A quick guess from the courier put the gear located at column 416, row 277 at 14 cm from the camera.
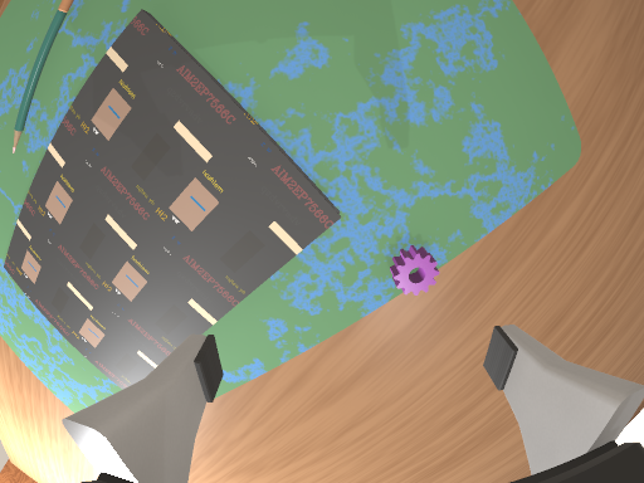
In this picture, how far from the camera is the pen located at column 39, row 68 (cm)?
12.7 cm
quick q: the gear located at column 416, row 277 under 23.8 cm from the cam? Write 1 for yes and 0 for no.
1
